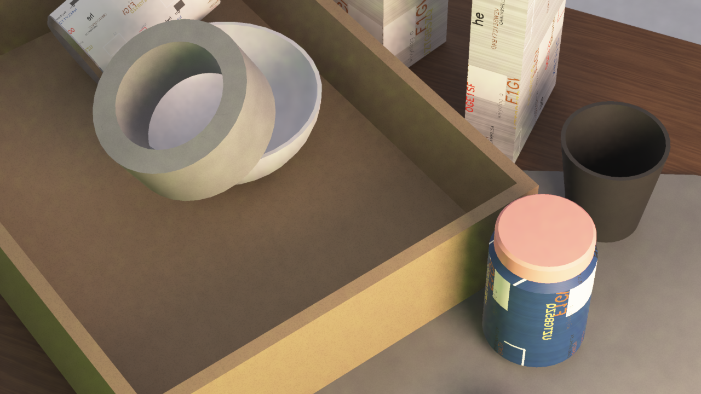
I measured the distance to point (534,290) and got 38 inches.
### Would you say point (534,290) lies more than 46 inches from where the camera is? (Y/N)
N

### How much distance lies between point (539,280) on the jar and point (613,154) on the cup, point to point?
7 inches

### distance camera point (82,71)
47.5 inches

